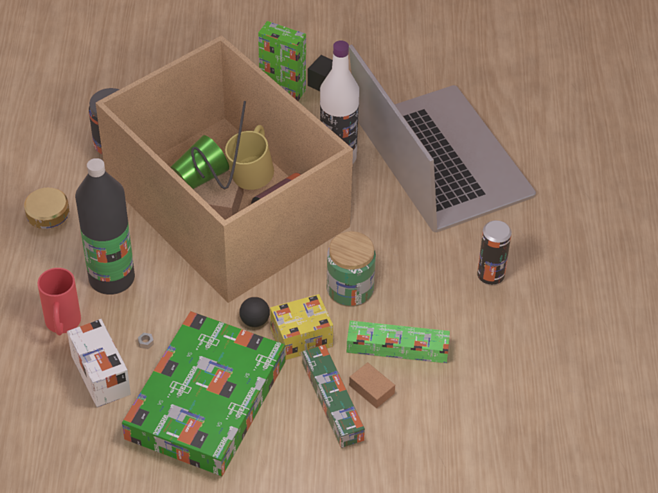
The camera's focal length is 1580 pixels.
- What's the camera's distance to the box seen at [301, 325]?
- 2.85 m
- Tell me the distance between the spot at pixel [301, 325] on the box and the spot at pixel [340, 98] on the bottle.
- 0.48 m
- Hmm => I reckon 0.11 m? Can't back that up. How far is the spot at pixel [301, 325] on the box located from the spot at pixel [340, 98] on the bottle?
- 0.48 m
